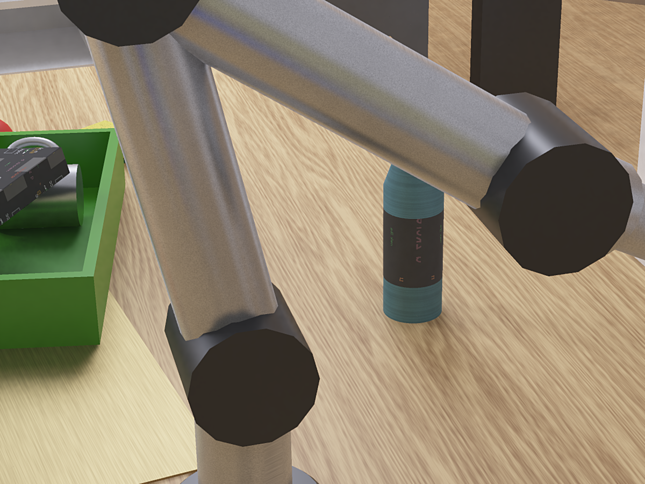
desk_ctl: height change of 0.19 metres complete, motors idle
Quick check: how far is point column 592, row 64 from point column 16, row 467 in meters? 3.153
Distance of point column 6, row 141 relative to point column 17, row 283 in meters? 0.394
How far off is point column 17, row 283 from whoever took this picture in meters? 1.392
